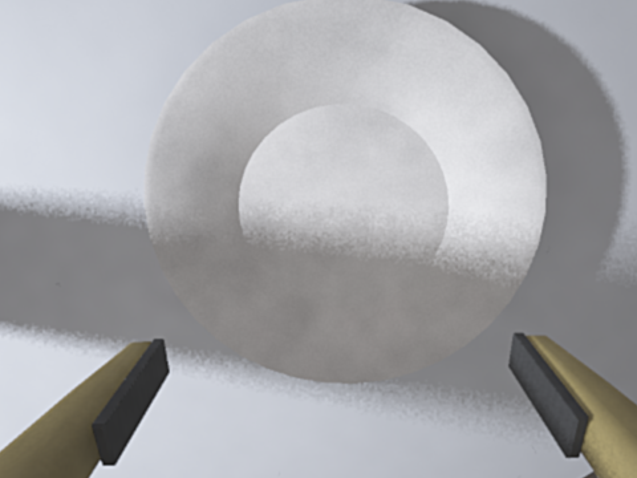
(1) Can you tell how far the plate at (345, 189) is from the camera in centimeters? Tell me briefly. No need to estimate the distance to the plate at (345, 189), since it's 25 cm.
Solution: 25 cm from the camera.
